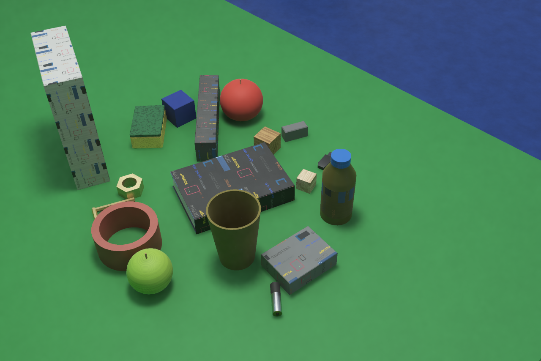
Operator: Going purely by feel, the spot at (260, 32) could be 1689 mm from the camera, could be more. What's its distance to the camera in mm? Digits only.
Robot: 1417
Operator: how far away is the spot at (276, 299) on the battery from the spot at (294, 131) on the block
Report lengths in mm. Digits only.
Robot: 361
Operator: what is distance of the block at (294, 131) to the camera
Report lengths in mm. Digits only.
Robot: 1139
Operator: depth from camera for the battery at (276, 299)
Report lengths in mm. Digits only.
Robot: 888
